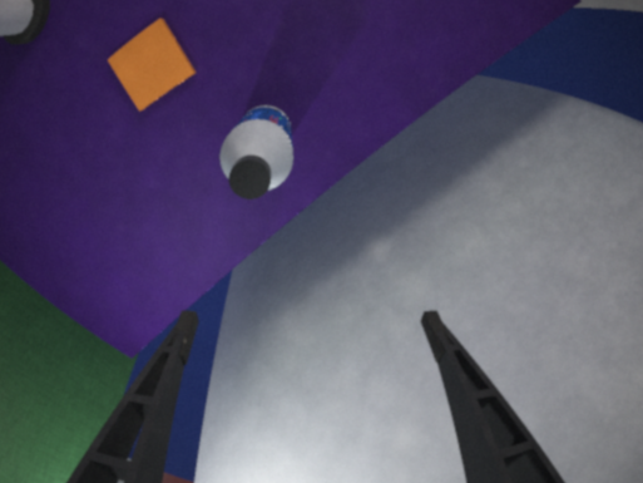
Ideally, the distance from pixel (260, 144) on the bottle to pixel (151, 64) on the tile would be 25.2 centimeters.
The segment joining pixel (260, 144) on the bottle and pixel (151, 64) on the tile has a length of 21.3 centimeters.
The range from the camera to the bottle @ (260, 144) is 23 centimeters.
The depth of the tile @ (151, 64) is 29.1 centimeters.
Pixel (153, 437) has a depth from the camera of 7.8 centimeters.
